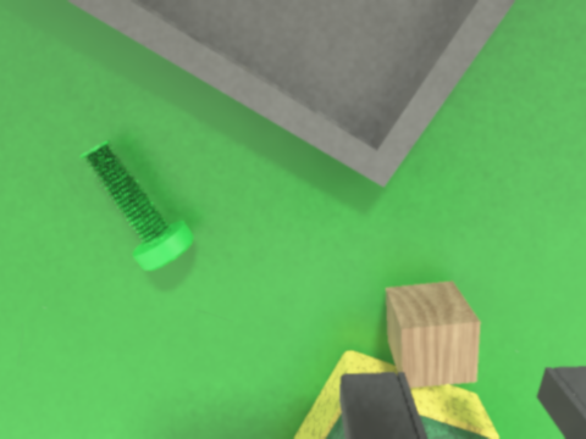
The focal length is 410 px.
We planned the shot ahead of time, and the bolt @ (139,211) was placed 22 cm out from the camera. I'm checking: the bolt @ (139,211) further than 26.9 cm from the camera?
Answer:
no
